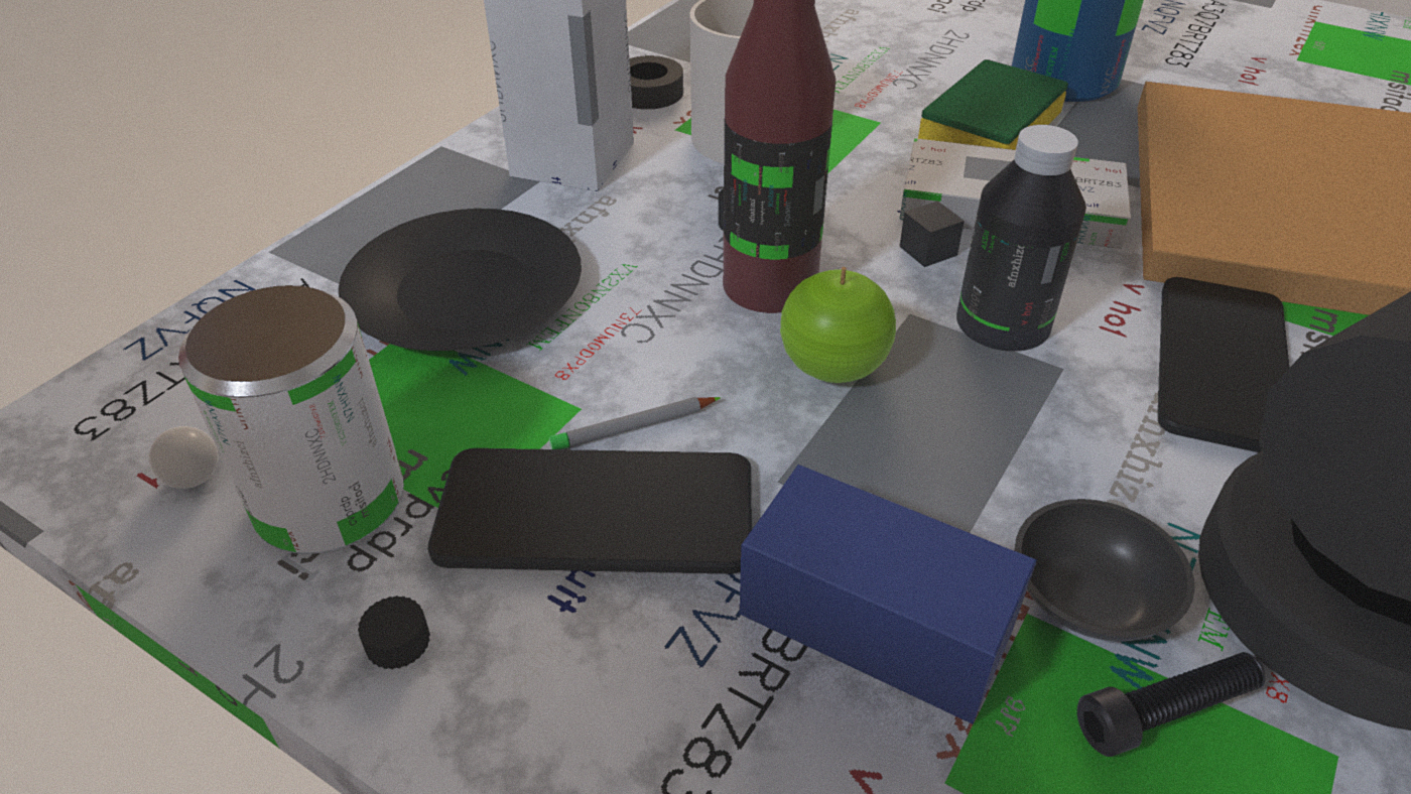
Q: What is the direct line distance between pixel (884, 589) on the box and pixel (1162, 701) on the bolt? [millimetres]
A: They're about 120 millimeters apart.
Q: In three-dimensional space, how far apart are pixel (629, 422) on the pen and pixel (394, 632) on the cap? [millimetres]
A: It's about 166 millimeters.
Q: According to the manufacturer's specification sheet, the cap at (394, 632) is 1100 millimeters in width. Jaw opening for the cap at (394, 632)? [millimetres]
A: I think there's been a mix-up: it looks like 28 millimeters, not 1100 millimeters.
